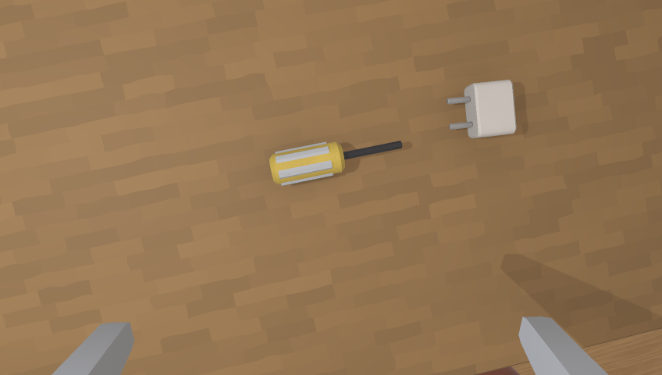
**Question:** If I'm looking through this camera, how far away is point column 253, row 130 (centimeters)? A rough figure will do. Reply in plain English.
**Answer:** The depth at point column 253, row 130 is 33 centimetres.

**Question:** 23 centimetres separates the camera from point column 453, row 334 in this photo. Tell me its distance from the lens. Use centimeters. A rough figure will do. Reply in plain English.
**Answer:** The camera sees point column 453, row 334 at a depth of 23 centimetres.

